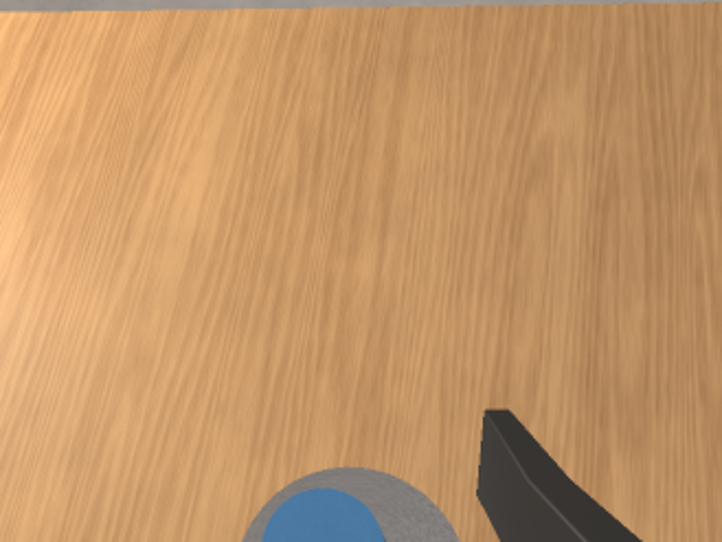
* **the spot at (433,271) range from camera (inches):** 16.8
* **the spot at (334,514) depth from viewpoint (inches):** 8.5
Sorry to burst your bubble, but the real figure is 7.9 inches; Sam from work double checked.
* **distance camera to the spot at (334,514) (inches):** 7.9
